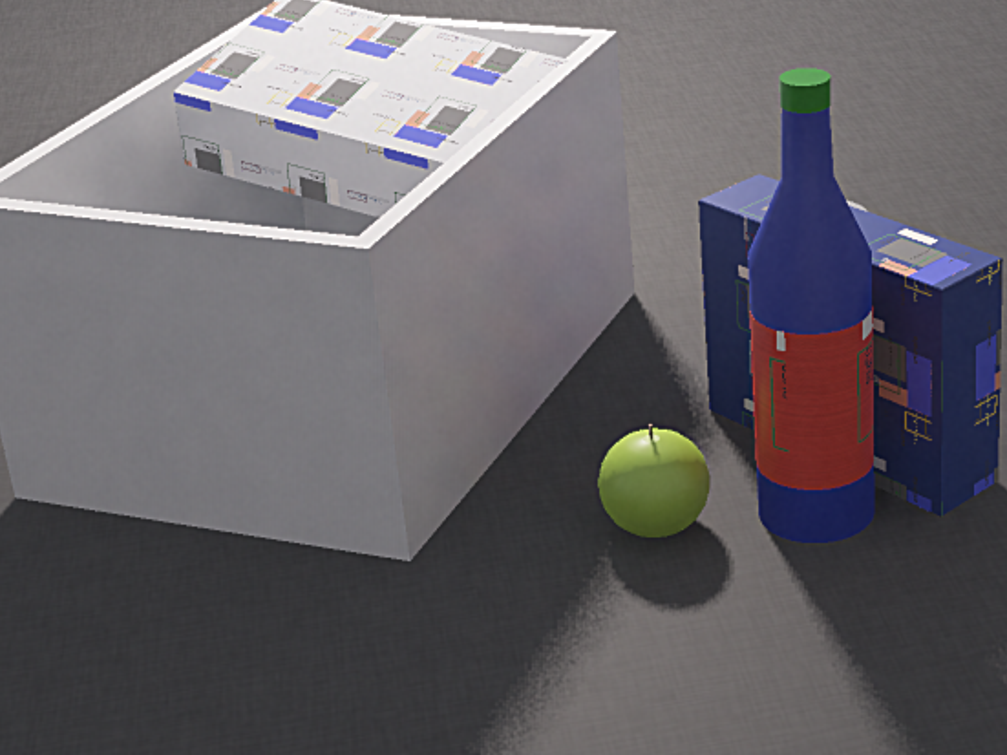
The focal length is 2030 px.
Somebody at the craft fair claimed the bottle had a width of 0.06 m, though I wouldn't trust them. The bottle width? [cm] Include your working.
Distance ≈ 124.0 cm
Edges: (750, 306), (871, 304)
Size in pixels = √((871 - 750)² + (306 - 304)²) = 121 px
Physical size = distance · size in pixels / focal length = 124.0 · 121 / 2030 = 7.4 cm
